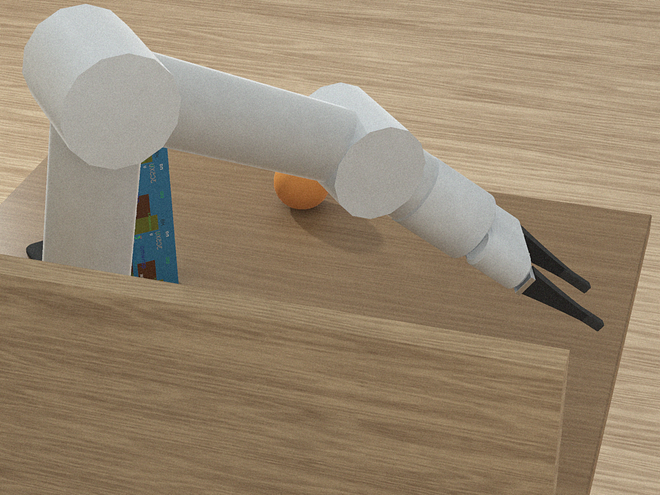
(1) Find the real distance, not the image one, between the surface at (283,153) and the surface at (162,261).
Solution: 44.5 cm.
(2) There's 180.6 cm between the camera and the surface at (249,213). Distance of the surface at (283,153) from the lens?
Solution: 123.9 cm.
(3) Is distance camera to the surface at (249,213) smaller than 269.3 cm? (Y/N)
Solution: Y.
